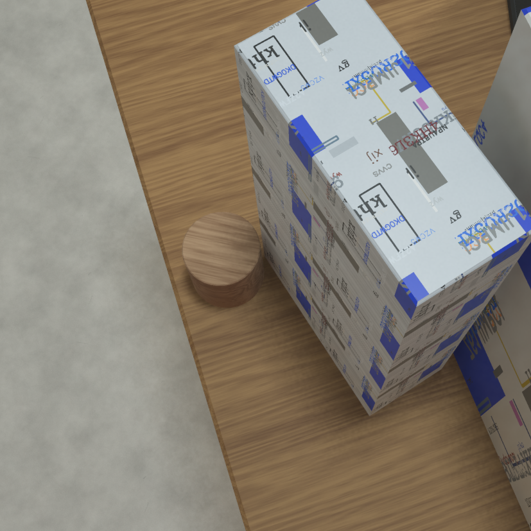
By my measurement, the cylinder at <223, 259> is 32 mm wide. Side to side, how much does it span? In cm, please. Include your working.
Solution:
Actual size = 3.2 cm (your figure)
No estimate is needed, so the answer is 3.2 cm.
